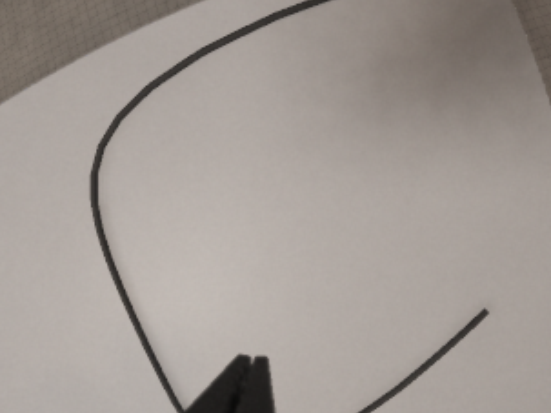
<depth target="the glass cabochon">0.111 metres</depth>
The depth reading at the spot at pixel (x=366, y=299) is 0.284 metres.
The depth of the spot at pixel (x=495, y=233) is 0.27 metres.
